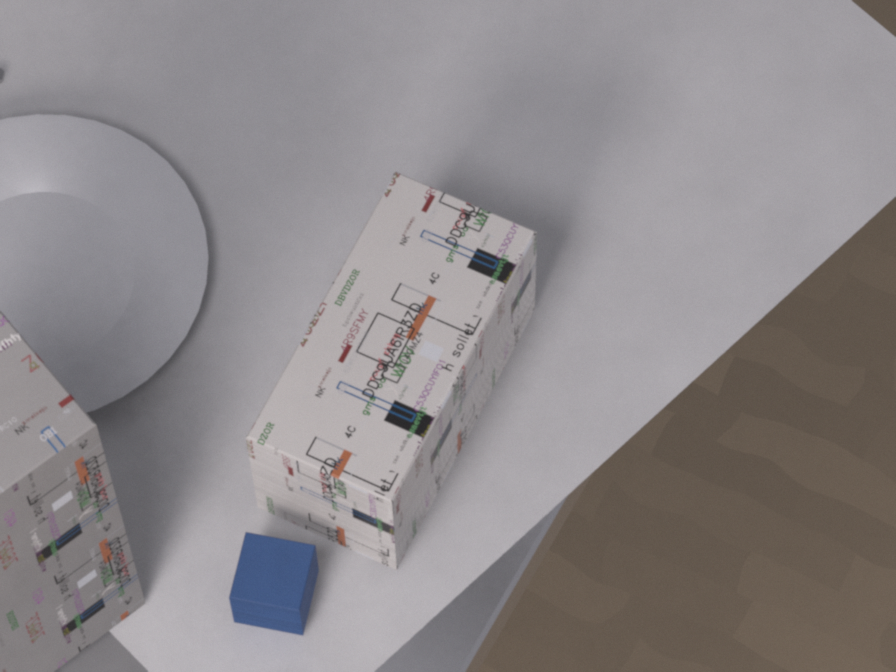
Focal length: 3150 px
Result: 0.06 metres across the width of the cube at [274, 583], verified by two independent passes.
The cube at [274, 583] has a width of 0.06 metres.
